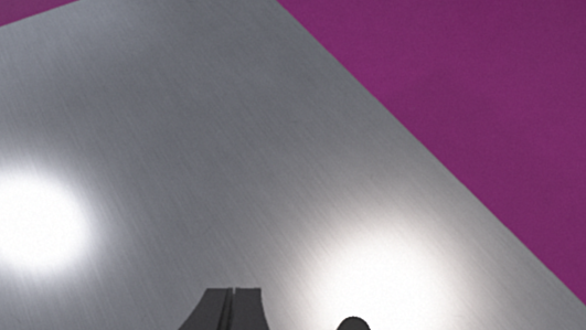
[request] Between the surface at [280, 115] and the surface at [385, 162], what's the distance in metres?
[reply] 0.13 m
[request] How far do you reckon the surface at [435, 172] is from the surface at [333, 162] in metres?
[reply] 0.109 m
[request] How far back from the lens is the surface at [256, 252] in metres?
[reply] 0.376 m
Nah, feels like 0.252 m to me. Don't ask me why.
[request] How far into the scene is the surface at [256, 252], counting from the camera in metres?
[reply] 0.376 m
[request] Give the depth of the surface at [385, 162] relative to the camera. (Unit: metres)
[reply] 0.432 m
